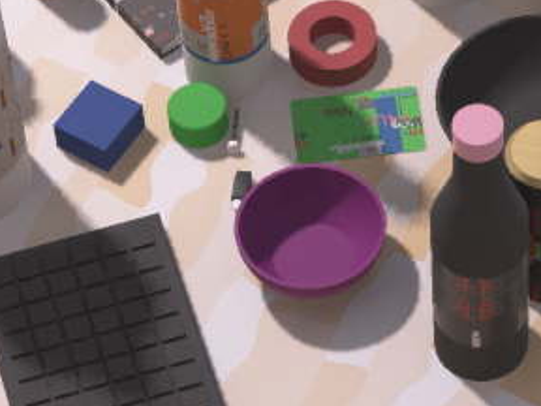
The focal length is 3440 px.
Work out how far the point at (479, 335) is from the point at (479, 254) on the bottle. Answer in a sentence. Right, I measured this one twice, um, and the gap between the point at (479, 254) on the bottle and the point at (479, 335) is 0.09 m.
In the real scene, the point at (479, 254) on the bottle and the point at (479, 335) are separated by 0.09 m, point to point.
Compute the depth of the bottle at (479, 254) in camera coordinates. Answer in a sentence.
In camera coordinates, the bottle at (479, 254) has a depth of 2.15 m.
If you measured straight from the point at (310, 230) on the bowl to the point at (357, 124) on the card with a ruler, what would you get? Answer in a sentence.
A straight line from the point at (310, 230) on the bowl to the point at (357, 124) on the card would be 0.1 m long.
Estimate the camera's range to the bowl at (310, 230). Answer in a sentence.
Along the camera's viewing axis, the bowl at (310, 230) is 2.34 m out.
